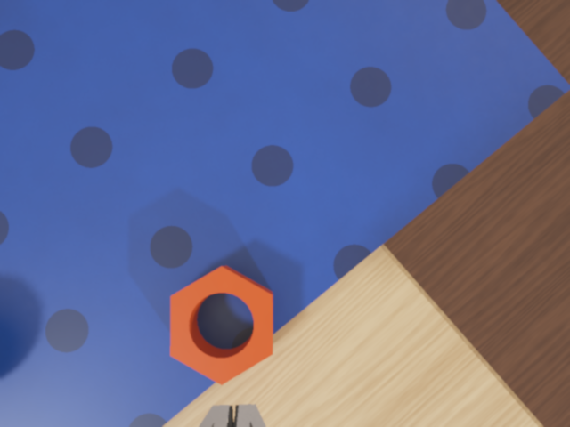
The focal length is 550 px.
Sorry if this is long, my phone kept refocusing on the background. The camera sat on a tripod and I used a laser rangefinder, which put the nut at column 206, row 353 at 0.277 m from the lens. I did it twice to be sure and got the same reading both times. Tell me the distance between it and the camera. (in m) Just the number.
0.277
